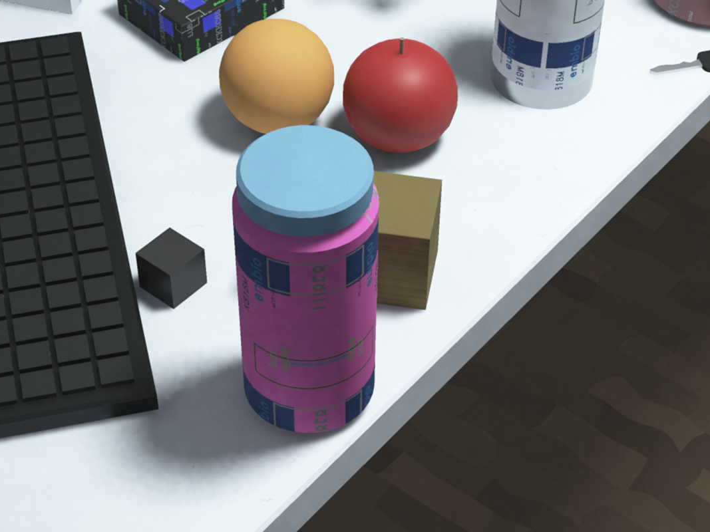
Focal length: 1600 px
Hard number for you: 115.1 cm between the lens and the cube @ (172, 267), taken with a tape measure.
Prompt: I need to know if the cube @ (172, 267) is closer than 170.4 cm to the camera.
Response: yes

